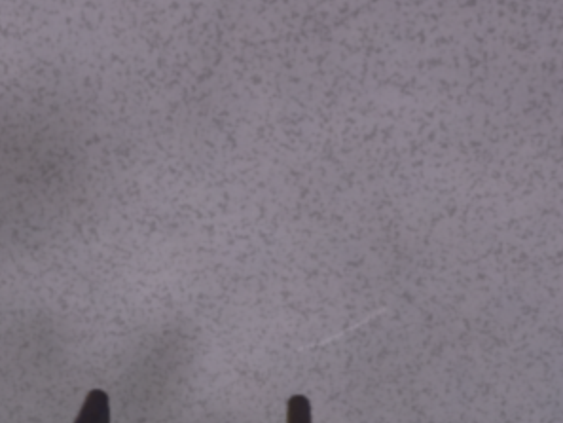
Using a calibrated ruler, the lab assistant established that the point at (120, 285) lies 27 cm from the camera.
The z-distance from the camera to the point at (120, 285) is 27 cm.
